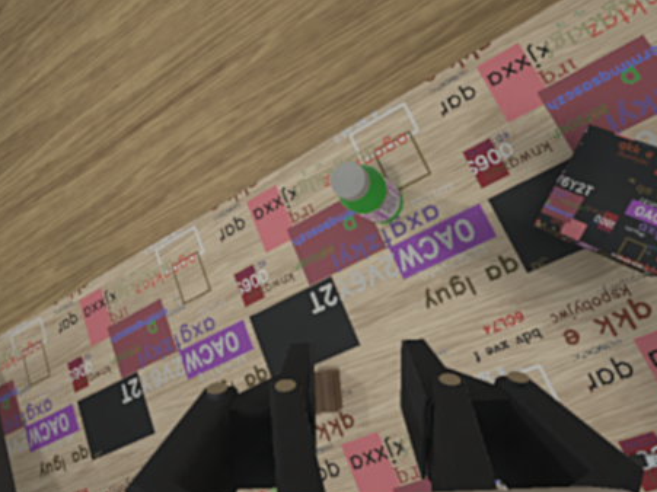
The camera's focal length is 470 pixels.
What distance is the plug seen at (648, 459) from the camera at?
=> 381 millimetres
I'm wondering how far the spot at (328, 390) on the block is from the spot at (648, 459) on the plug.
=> 273 millimetres
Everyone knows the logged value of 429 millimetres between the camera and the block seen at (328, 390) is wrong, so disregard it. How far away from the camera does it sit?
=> 470 millimetres
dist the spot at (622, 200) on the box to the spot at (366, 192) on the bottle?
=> 207 millimetres
